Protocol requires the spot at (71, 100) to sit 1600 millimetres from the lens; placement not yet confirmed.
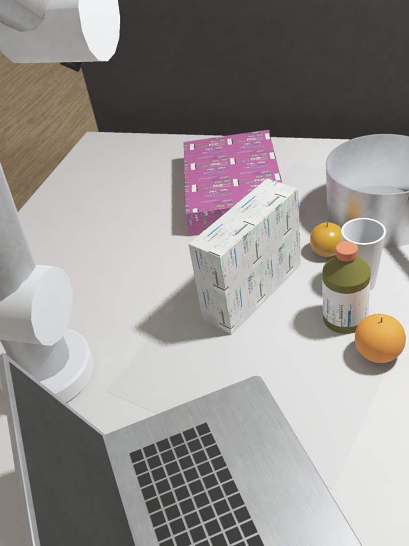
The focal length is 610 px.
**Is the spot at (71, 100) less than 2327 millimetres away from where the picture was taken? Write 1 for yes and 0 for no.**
0

